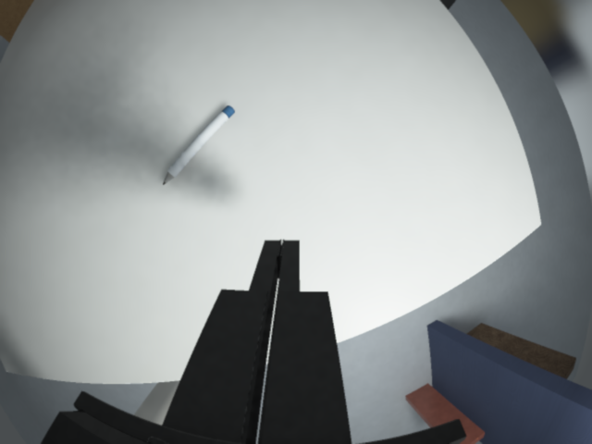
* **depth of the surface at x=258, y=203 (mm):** 208
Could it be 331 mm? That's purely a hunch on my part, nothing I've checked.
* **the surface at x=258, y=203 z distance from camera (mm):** 208
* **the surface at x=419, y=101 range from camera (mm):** 232
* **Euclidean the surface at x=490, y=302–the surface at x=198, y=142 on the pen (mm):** 1804
